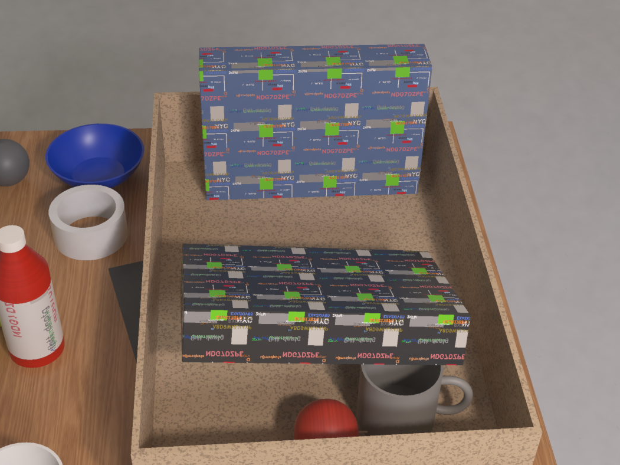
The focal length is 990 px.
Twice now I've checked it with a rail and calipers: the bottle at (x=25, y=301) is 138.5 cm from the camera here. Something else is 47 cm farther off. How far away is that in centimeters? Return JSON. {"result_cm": 185.5}
